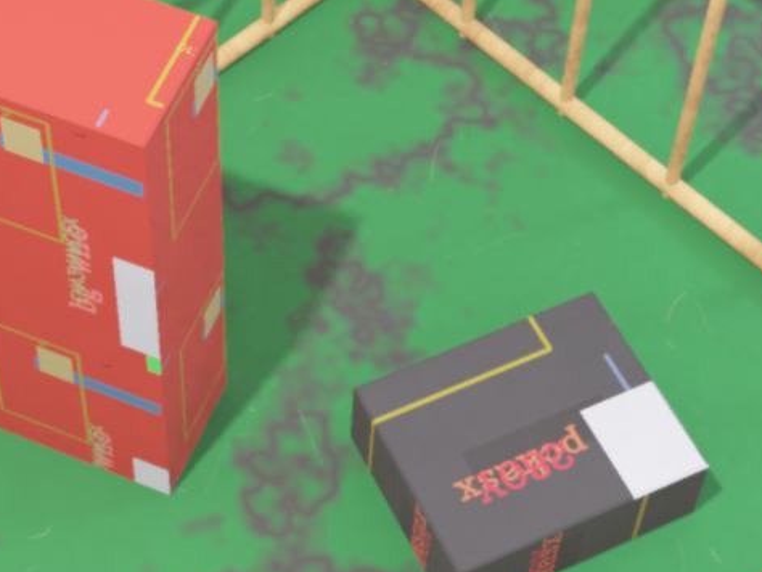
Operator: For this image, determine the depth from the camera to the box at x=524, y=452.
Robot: About 0.604 m.
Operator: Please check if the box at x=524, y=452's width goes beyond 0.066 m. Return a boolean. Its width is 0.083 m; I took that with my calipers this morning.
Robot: True.
